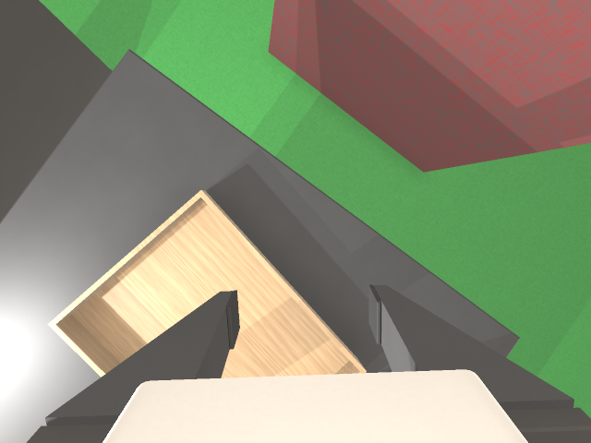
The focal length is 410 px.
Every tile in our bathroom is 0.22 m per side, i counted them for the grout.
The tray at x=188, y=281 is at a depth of 0.431 m.
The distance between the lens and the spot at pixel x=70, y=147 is 0.414 m.
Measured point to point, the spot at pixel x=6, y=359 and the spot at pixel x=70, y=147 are 0.227 m apart.
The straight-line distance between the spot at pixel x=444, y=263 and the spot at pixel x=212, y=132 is 0.979 m.
